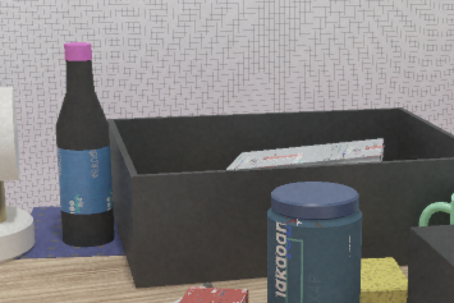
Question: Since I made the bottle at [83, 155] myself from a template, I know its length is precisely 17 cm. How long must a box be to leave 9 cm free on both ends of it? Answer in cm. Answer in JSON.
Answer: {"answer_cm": 35}

